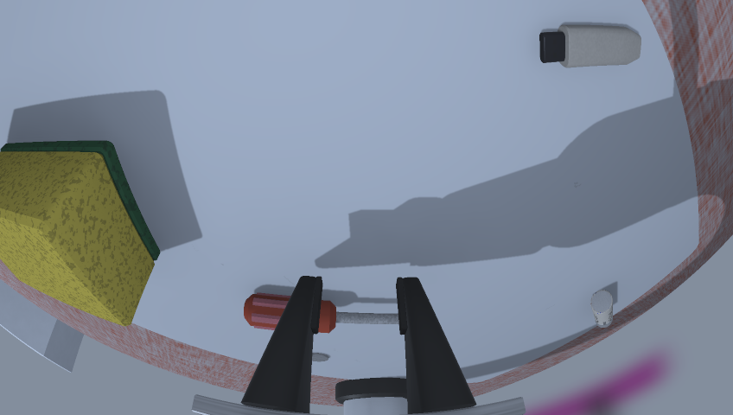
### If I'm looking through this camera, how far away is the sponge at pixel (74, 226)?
5 cm.

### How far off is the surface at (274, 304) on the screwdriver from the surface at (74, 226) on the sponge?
About 9 cm apart.

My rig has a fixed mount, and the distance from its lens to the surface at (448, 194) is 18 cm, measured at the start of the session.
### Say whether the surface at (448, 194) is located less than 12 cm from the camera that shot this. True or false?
false

